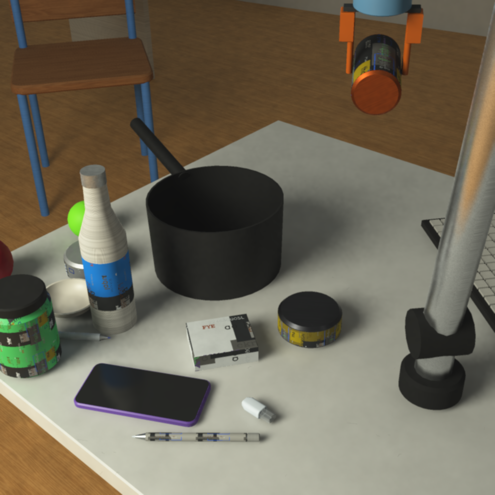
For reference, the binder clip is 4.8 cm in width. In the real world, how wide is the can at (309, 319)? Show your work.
Distance from the camera ~ 93.5 cm
Edges: (277, 319), (341, 319)
Span in the image = 341 - 277 = 64 px
Focal length ~ 720 px
Physical span = distance from the camera * span in the image / focal length = 93.5 * 64 / 720 = 8.3 cm
